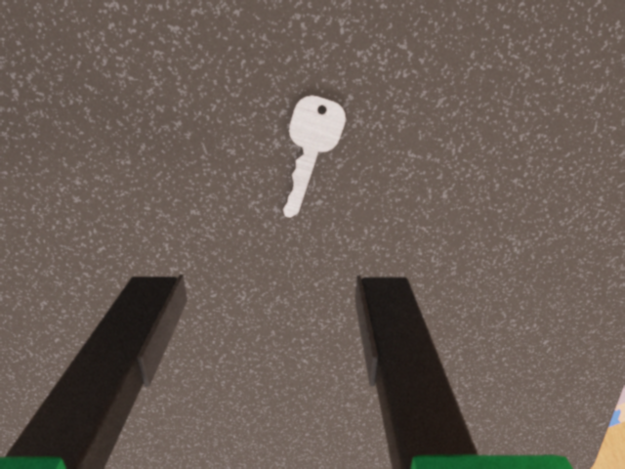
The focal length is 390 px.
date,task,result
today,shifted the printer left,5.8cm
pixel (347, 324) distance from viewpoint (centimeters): 21.7
